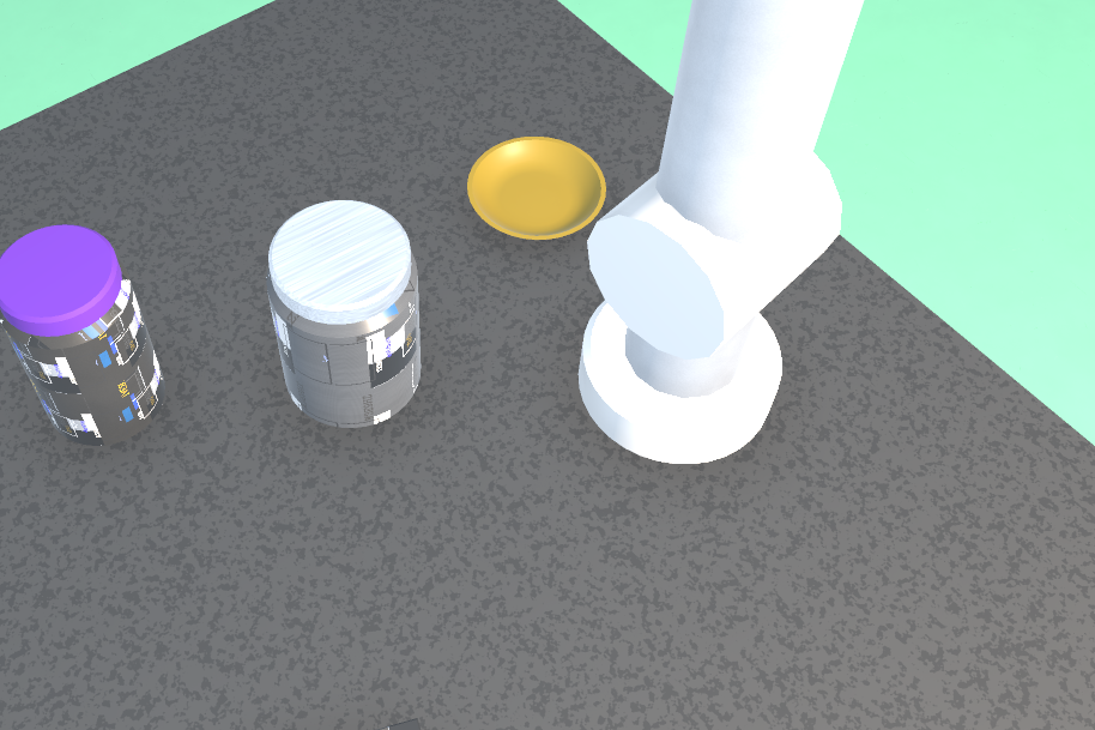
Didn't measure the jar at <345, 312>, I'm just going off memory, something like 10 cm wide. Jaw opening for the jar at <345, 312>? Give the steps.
Depth ≈ 62.0 cm
Edge pixels: (273, 316), (418, 311)
Apparent span = √((418 − 273)² + (316 − 311)²) = 145 px
Focal length ≈ 1240 px
True span = depth × apparent span ÷ focal length = 62.0 × 145 ÷ 1240 = 7.2 cm
